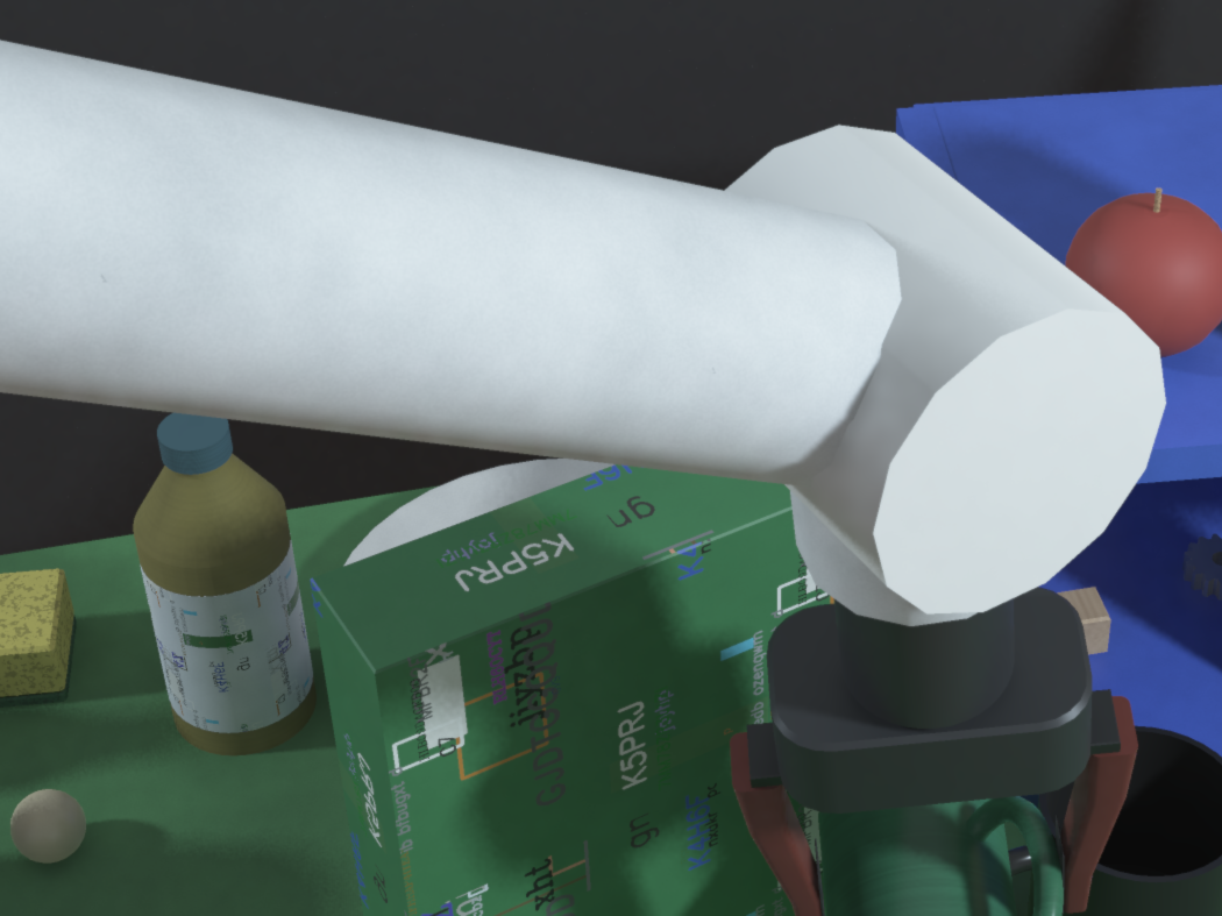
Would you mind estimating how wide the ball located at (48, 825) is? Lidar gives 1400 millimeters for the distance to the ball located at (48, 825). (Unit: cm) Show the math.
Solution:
Depth ≈ 140.0 cm (from the question)
Endpoints: (11, 825), (85, 825)
Size in the image = 85 − 11 = 74 px
Focal length ≈ 2510 px
Actual size = depth × size in the image / focal length = 140.0 × 74 / 2510 = 4.1 cm
